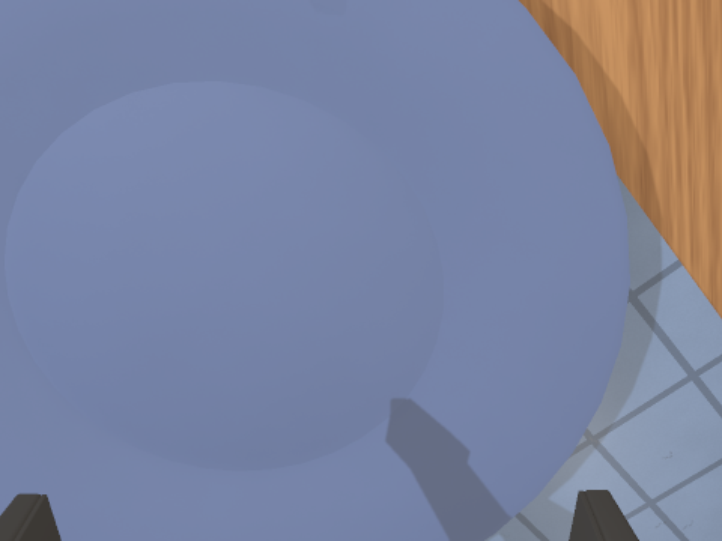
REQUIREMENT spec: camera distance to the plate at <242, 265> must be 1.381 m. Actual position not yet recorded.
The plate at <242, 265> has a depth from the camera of 0.2 m.
